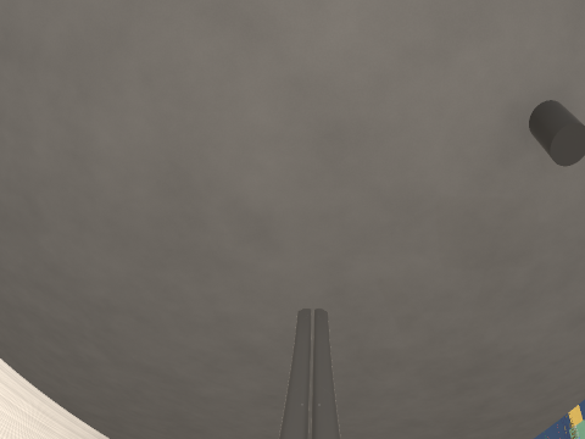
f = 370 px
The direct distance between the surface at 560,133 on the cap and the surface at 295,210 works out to 16.2 centimeters.
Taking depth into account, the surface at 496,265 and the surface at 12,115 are 37.5 centimeters apart.
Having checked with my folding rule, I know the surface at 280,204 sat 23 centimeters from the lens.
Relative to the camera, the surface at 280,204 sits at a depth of 23 centimeters.
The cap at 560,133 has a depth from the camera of 14.5 centimeters.
